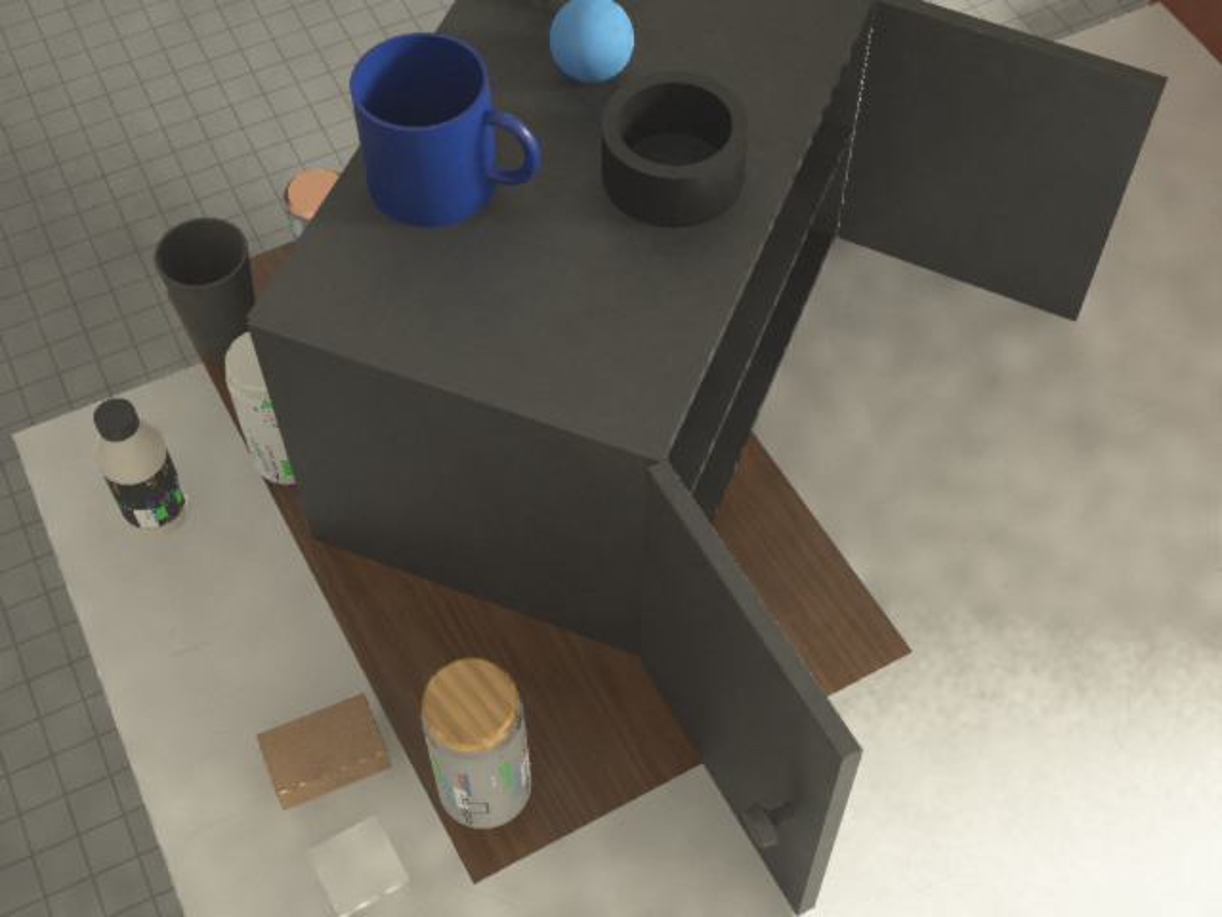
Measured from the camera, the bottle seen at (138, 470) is 47.5 inches away.
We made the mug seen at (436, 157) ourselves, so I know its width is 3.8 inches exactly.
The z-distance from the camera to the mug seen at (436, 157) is 40.7 inches.
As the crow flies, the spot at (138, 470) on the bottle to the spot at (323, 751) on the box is 9.7 inches.
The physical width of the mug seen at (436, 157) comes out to 3.8 inches.
